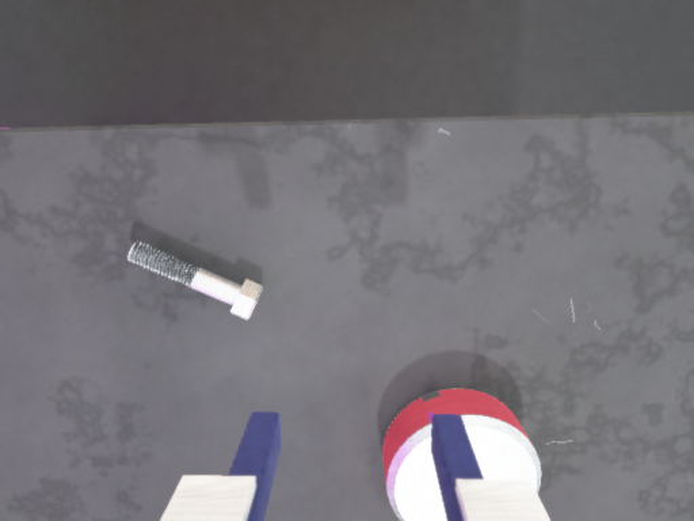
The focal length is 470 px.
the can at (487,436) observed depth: 24.4 centimetres
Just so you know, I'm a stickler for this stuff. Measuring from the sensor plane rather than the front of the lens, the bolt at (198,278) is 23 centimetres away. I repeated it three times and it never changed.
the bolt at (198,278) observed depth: 23 centimetres
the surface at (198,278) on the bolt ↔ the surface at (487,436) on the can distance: 16.4 centimetres
